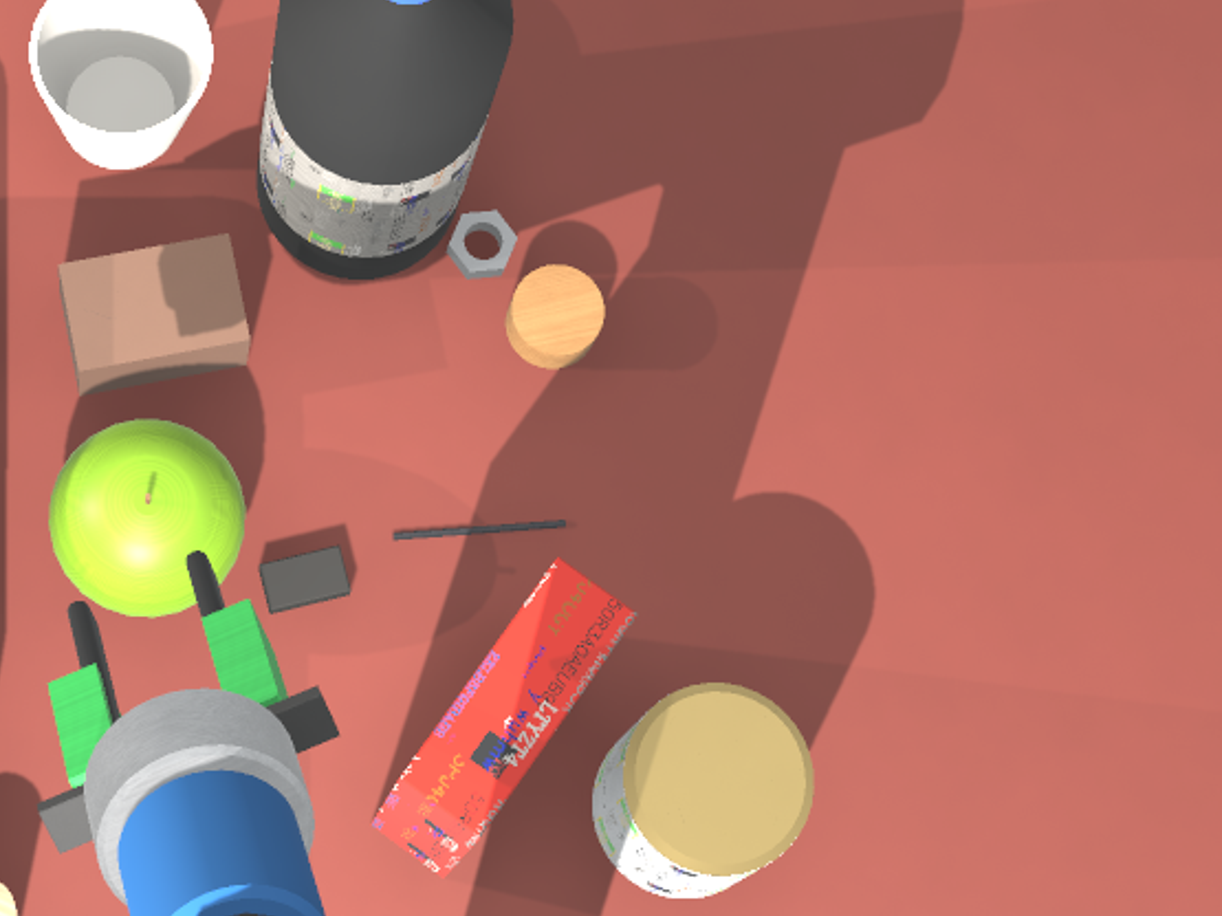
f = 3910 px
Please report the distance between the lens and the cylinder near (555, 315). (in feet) 5.4
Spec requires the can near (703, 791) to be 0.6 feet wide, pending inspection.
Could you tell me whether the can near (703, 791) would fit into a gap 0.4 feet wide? yes
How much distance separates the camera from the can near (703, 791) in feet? 4.9
